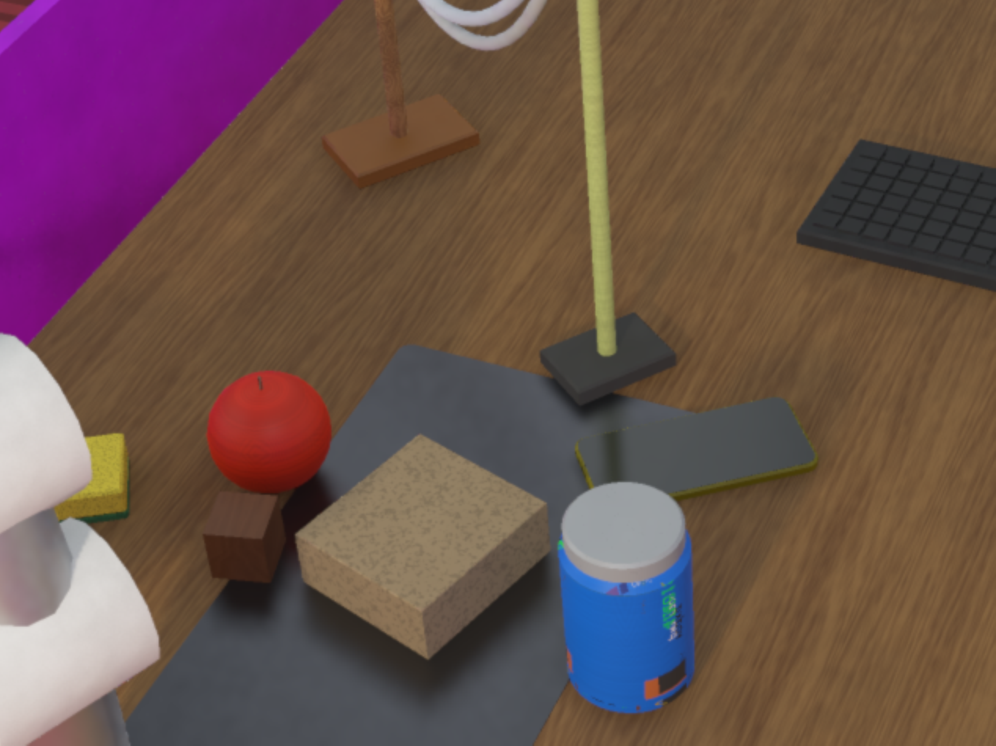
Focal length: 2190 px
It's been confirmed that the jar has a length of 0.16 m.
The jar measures 0.08 m across.
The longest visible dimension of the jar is 0.16 m.
